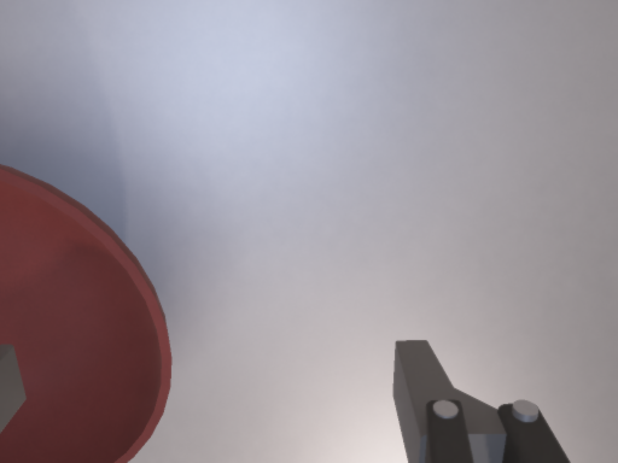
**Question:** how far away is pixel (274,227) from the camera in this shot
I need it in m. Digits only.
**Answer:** 0.185

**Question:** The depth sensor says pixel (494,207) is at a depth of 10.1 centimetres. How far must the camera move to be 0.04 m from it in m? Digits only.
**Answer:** 0.061

